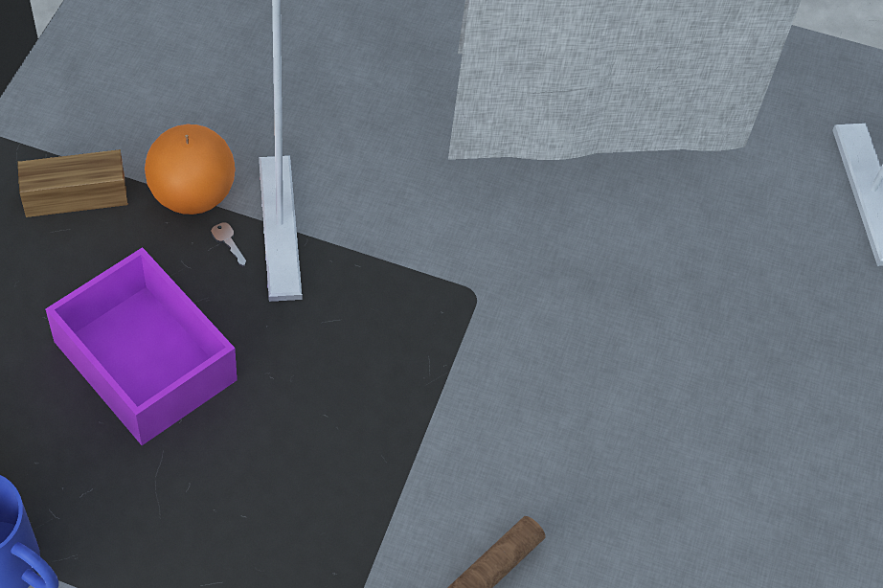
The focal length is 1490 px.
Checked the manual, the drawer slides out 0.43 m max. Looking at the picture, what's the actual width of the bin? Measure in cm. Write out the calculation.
Depth ≈ 128.9 cm
Edge pixels: (90, 280), (196, 407)
Size in pixels = √((196 − 90)² + (407 − 280)²) = 165 px
Real size = depth × size in pixels ÷ focal length = 128.9 × 165 ÷ 1490 = 14.3 cm
